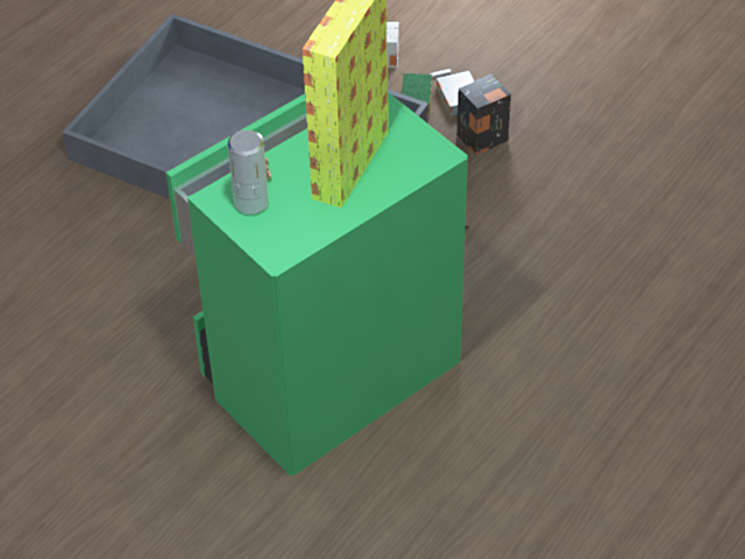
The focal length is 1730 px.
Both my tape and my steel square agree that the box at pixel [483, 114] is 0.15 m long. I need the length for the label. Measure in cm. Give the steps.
True size = 15.0 cm (your figure)
No estimate is needed, so the answer is 15.0 cm.
